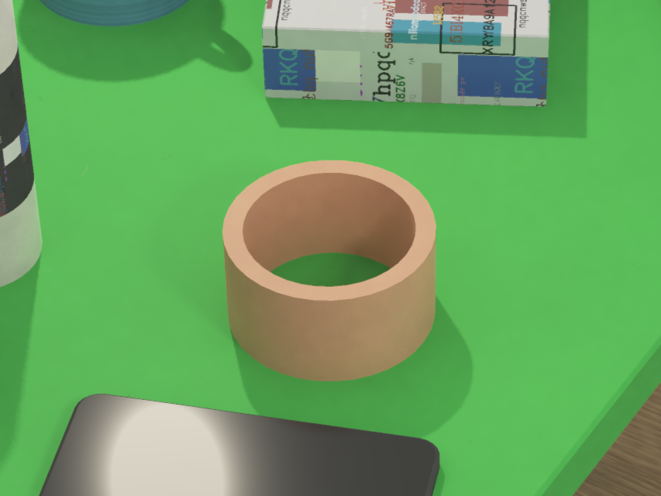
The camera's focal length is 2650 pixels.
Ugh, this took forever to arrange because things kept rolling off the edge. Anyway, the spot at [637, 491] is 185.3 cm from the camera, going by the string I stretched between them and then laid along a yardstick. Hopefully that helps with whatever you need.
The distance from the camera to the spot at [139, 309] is 96.8 cm.
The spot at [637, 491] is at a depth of 185.3 cm.
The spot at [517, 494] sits 89.6 cm from the camera.
